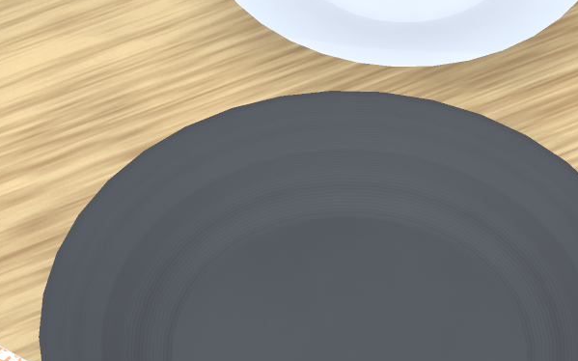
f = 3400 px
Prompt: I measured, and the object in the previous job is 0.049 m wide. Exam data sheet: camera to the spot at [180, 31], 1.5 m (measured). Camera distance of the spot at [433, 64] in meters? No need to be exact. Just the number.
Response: 1.5

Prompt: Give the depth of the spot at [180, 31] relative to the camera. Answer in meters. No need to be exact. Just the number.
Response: 1.5

